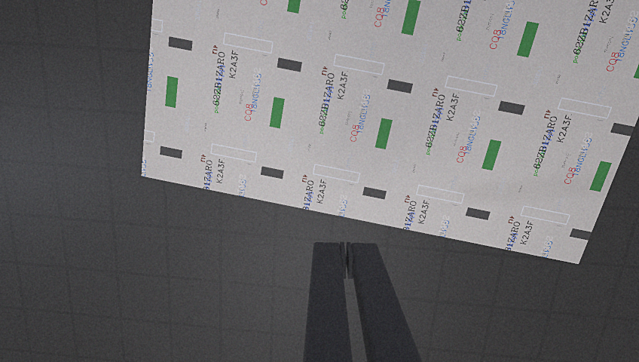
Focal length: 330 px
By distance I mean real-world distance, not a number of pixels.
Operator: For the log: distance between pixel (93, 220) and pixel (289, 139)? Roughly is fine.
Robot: 0.15 m.
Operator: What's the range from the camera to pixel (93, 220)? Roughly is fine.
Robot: 0.23 m.
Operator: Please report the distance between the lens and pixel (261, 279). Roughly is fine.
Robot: 0.24 m.
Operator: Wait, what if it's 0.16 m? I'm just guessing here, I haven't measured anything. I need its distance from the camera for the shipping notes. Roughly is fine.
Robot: 0.24 m.
